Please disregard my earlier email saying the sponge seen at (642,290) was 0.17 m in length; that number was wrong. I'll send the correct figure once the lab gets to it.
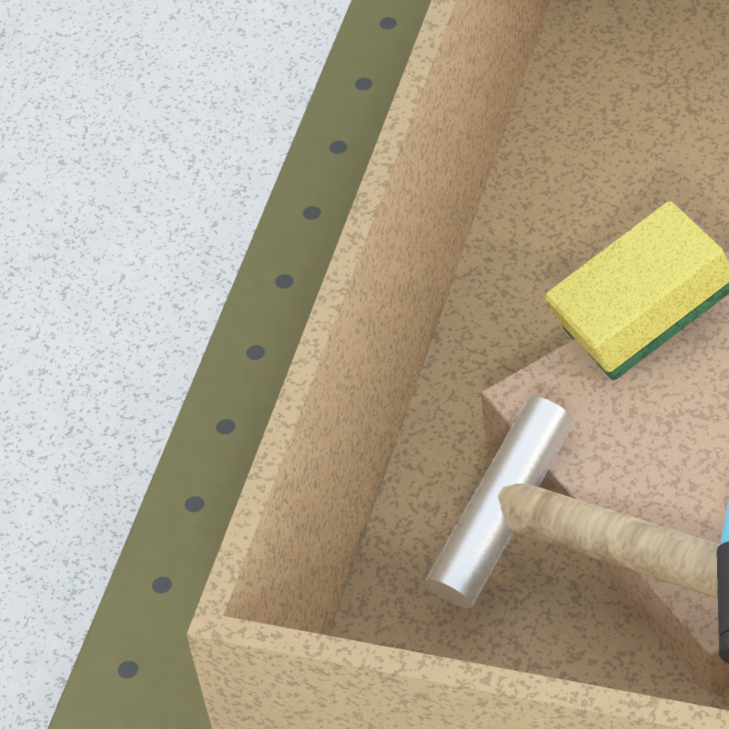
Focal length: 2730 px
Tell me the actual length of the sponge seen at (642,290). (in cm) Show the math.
Distance from the camera ≈ 141.2 cm
Edge pixels: (576, 339), (710, 238)
Size in the image = √((710 - 576)² + (339 - 238)²) = 168 px
True size = distance from the camera × size in the image / focal length = 141.2 × 168 / 2730 = 8.7 cm
